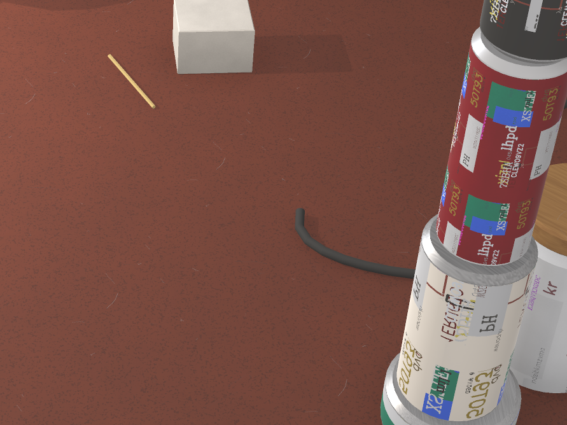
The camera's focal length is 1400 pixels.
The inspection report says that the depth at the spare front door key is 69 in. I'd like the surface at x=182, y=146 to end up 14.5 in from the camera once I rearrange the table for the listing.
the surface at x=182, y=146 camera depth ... 42.7 in
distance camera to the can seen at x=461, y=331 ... 31.1 in
